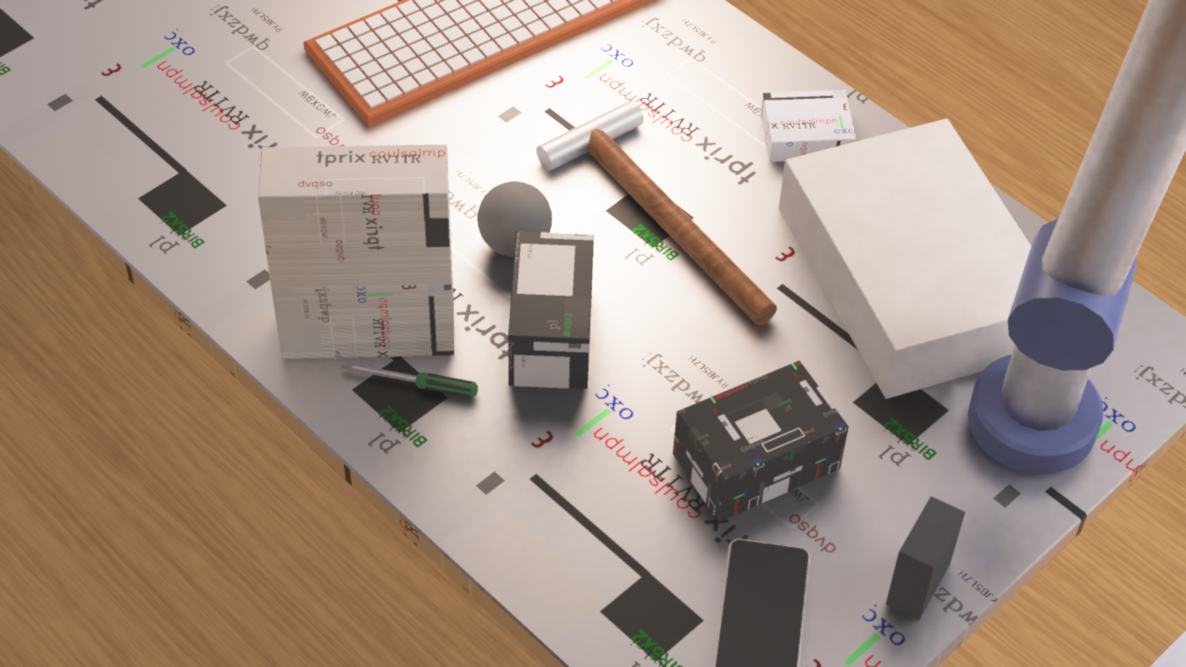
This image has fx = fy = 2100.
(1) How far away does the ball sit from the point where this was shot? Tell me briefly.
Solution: Around 1.9m.
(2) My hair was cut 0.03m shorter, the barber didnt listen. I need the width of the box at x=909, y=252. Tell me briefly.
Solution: Approximately 0.18m.
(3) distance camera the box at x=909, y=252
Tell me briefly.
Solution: About 1.88m from the camera.
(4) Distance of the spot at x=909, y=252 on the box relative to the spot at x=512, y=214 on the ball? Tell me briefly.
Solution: Around 0.36m.
